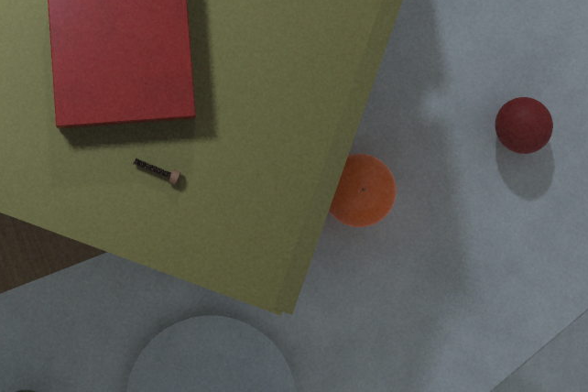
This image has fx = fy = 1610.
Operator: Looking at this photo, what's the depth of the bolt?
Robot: around 1.2 meters
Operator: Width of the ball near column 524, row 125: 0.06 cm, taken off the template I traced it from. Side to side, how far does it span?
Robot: It looks closer to 0.06 meters, so I'd double-check that 0.06 cm.
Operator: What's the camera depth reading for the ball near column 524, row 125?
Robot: around 1.57 meters
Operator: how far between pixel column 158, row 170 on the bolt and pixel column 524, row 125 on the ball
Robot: around 0.51 meters
